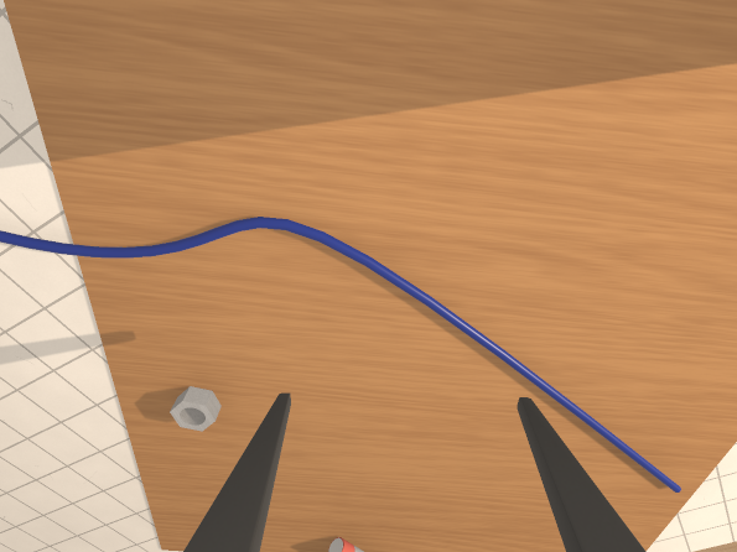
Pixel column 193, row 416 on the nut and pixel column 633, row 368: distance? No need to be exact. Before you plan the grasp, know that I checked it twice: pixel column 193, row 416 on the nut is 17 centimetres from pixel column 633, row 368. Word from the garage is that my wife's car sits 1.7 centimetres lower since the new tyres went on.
Straight line: 17 centimetres.

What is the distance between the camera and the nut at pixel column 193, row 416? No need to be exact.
17 centimetres from the camera.

